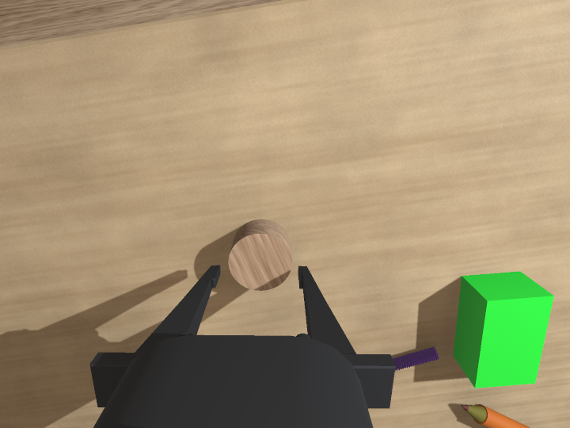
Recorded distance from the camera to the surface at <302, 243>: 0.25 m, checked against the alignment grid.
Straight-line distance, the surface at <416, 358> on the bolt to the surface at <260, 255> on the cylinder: 0.15 m.
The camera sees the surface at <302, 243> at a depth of 0.25 m.
